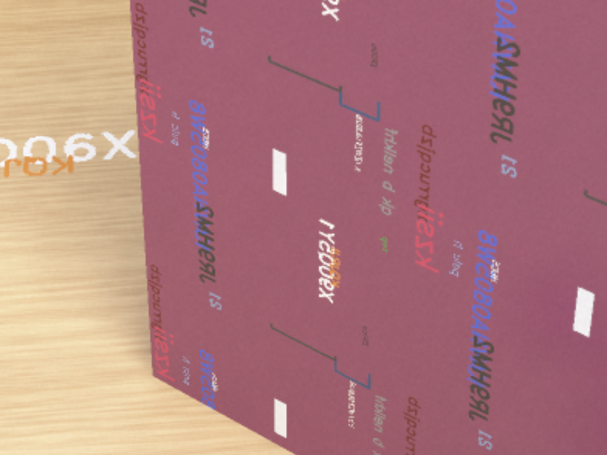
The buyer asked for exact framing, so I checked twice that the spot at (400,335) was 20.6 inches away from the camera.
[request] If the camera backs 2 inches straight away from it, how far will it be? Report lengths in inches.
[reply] That comes to 22.6 inches.
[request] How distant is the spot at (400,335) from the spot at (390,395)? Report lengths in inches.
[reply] I get 1 inch.
